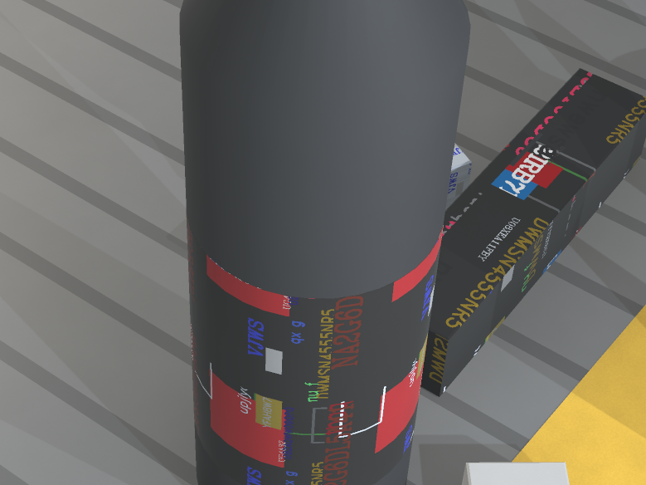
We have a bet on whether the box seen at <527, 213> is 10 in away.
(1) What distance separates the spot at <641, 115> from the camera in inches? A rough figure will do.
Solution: 28 in
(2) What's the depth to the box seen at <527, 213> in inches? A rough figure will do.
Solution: 26 in
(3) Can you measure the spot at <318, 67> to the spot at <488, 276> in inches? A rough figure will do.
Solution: 10 in
